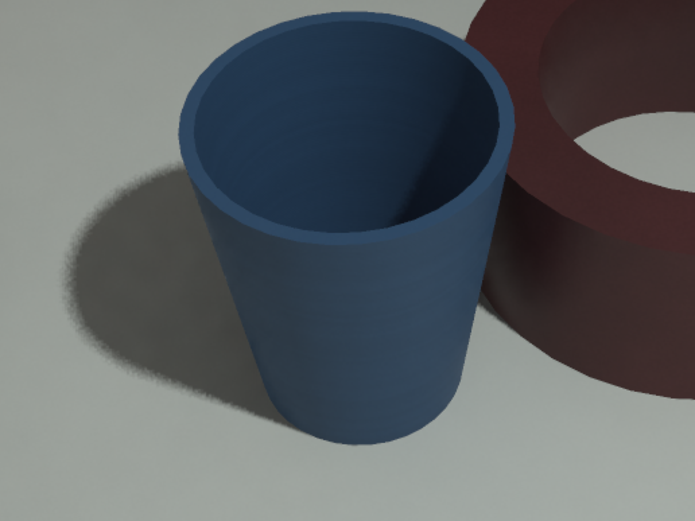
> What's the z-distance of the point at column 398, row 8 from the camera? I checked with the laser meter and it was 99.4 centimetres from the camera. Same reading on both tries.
99.4 centimetres.
